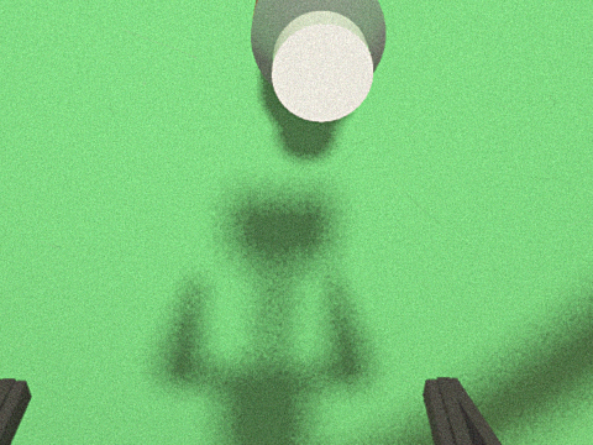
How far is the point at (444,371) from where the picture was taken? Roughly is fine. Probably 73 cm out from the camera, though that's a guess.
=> around 41 cm
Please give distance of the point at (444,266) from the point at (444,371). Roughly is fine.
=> around 9 cm
